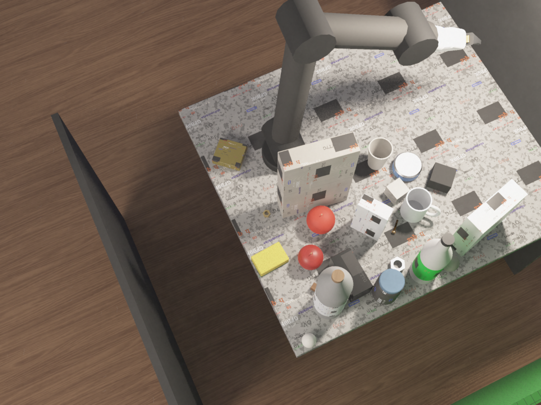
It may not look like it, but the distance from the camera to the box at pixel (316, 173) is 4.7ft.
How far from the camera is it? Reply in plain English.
4.7ft, as you mentioned.
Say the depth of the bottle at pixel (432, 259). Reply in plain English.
It's 4.7ft away.
